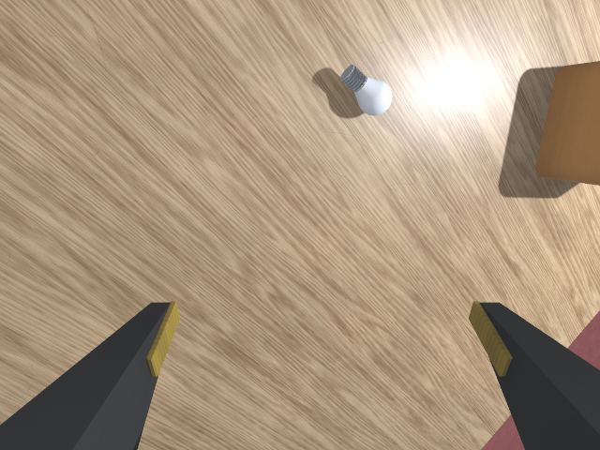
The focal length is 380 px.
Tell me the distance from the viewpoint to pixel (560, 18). Along the camera's viewing axis, pixel (560, 18) is 303 millimetres out.
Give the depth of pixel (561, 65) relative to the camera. The depth at pixel (561, 65) is 315 millimetres.
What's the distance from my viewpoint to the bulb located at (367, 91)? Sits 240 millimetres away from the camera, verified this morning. The distance between the lens and the bulb located at (367, 91) is 240 millimetres.
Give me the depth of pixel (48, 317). Pixel (48, 317) has a depth from the camera of 220 millimetres.
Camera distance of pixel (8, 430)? The camera is separated from pixel (8, 430) by 81 millimetres.
